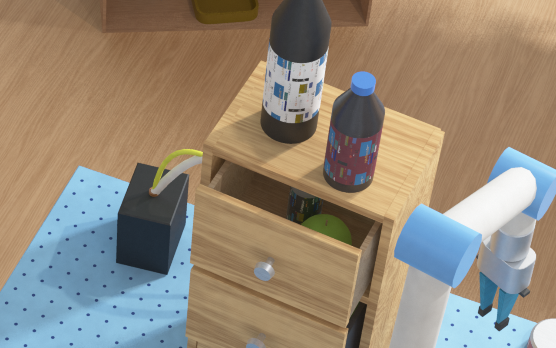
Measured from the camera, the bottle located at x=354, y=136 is 8 ft away.
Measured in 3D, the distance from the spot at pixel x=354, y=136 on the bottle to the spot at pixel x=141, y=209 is 2 ft.
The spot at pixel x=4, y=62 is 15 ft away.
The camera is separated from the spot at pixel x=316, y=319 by 9 ft.
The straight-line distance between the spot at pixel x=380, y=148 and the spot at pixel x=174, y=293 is 2 ft.
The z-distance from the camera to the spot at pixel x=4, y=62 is 15 ft.
